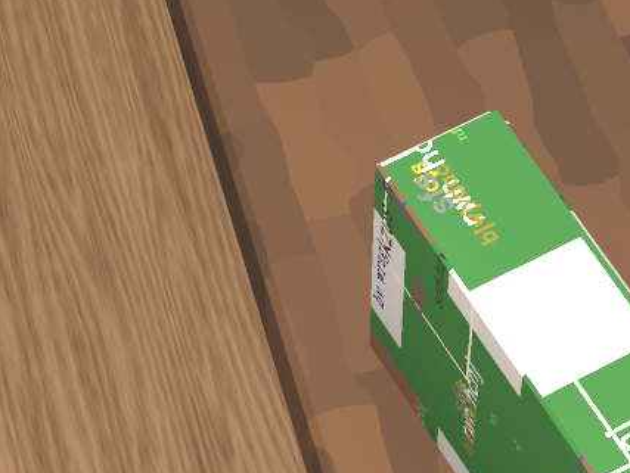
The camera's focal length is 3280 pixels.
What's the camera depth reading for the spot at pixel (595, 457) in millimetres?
646
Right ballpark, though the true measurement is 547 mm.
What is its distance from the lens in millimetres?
547
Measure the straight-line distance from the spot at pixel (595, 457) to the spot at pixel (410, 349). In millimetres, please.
70
